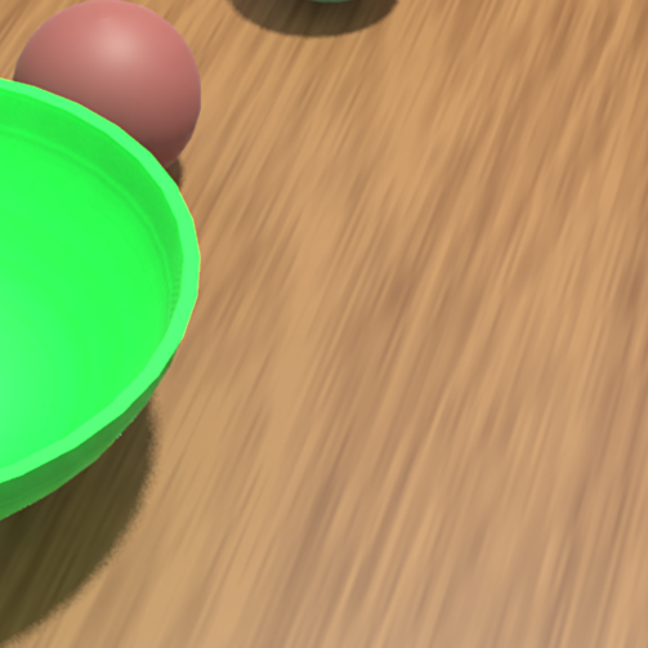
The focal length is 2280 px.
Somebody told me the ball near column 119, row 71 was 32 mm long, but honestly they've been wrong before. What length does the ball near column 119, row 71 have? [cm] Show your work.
Distance ≈ 50.3 cm
Opposite edges: (43, 23), (198, 113)
Size in the image = √((198 - 43)² + (113 - 23)²) = 179 px
Physical size = distance · size in the image / focal length = 50.3 · 179 / 2280 = 3.9 cm
